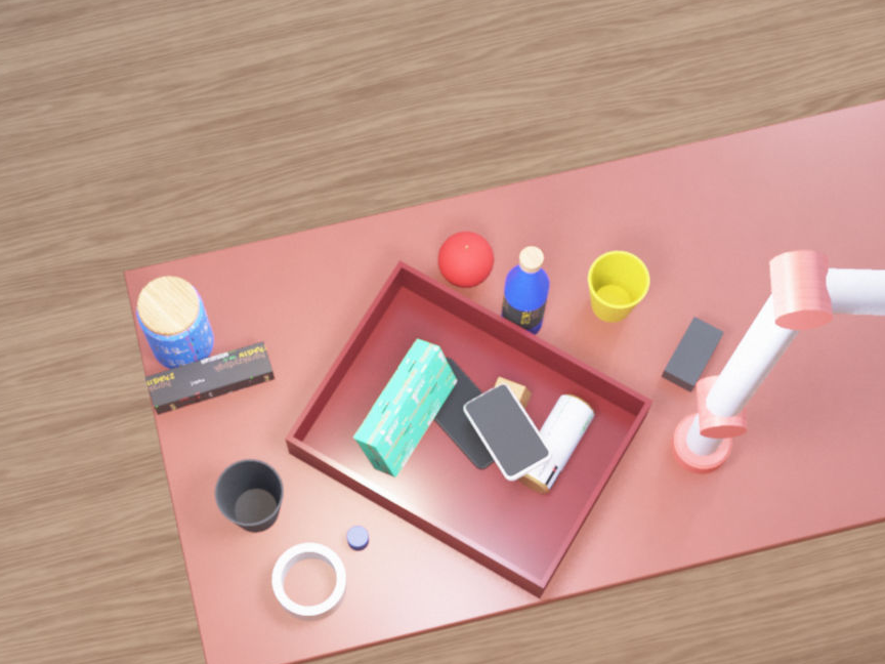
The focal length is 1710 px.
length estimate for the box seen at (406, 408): 18 centimeters
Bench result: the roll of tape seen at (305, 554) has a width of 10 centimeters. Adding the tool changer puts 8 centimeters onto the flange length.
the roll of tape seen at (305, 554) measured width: 10 centimeters
